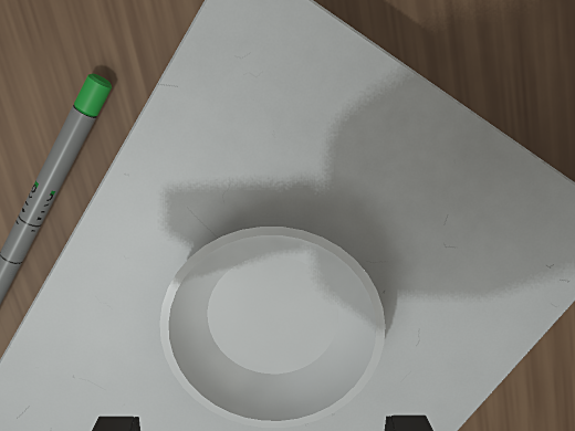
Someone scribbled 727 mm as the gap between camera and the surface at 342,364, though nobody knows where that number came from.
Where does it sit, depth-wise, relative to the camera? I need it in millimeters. Approx. 214 mm.
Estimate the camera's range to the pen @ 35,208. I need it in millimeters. Approx. 224 mm.
